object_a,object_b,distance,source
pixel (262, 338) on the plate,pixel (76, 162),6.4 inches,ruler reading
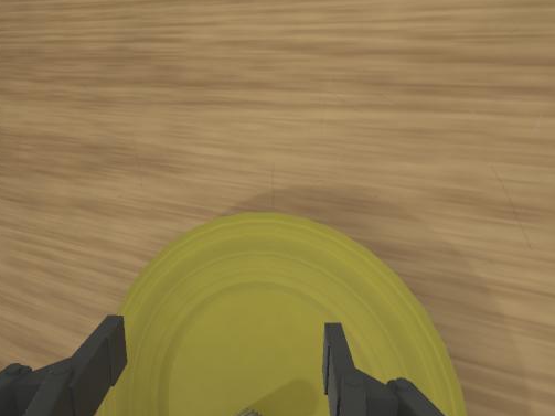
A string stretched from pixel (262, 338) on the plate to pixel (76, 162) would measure 6.4 inches.
